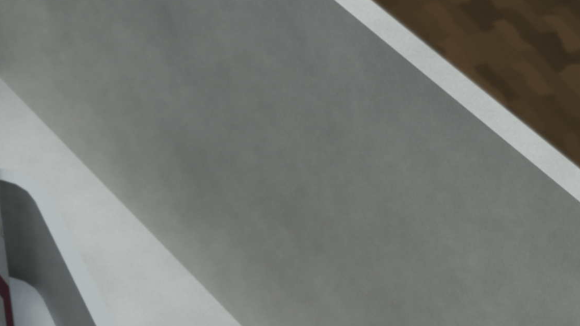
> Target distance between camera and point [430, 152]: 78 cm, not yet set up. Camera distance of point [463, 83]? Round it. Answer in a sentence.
I'd estimate 55 cm.
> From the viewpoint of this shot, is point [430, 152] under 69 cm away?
yes
